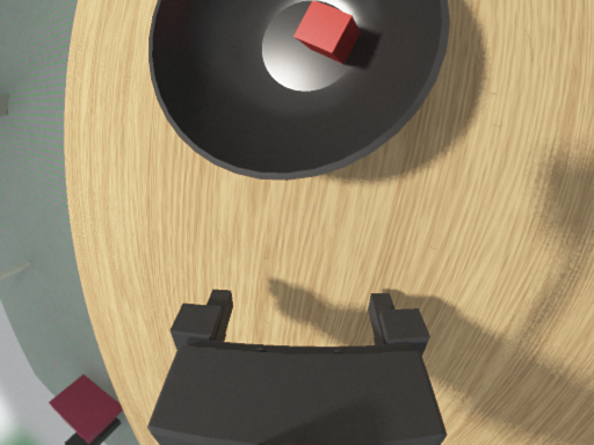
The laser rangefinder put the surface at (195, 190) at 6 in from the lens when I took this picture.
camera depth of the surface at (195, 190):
6 in
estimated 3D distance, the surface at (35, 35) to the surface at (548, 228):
65.2 in
